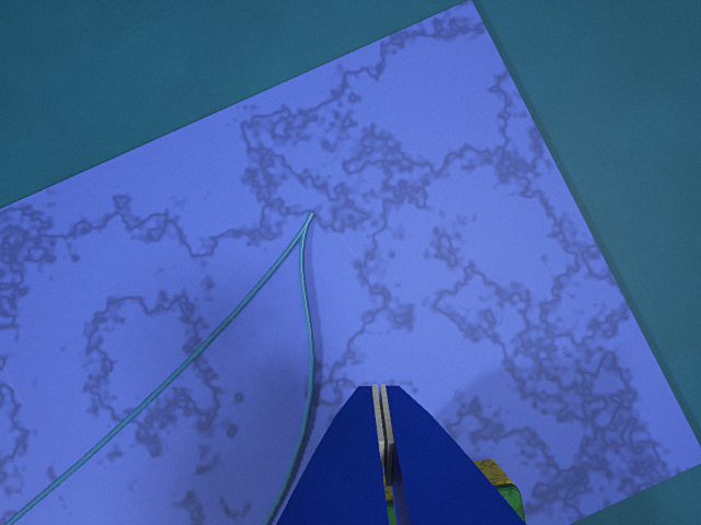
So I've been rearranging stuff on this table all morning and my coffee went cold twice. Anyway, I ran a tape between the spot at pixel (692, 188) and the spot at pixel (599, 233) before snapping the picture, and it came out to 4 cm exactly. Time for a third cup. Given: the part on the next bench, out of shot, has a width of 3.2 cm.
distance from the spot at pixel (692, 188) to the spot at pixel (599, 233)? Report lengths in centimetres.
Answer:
4 cm.
